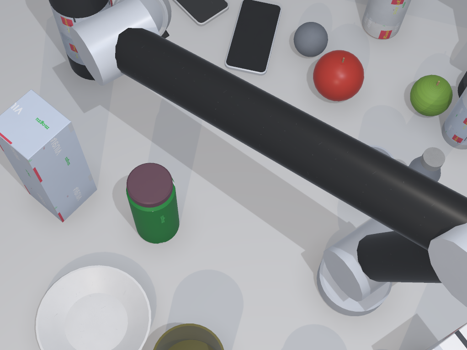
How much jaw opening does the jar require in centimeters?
around 6.1 centimetres
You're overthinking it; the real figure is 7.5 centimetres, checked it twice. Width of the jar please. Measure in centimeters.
7.5 centimetres
